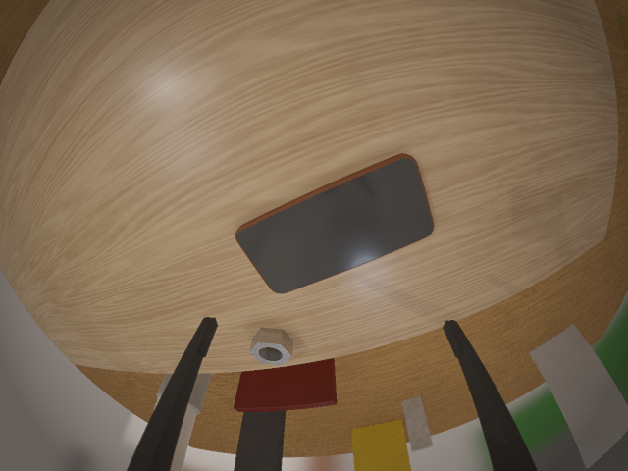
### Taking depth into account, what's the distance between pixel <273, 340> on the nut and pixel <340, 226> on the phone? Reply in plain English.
Pixel <273, 340> on the nut and pixel <340, 226> on the phone are 132 millimetres apart.

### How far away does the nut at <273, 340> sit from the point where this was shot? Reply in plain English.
The camera is separated from the nut at <273, 340> by 220 millimetres.

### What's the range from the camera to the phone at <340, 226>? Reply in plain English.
The z-distance from the camera to the phone at <340, 226> is 173 millimetres.

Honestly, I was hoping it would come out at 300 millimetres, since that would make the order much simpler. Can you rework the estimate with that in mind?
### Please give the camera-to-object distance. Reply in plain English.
The distance from the camera to the phone at <340, 226> is 173 millimetres.

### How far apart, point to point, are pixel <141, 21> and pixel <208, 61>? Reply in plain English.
In the real scene, pixel <141, 21> and pixel <208, 61> are separated by 80 millimetres, point to point.

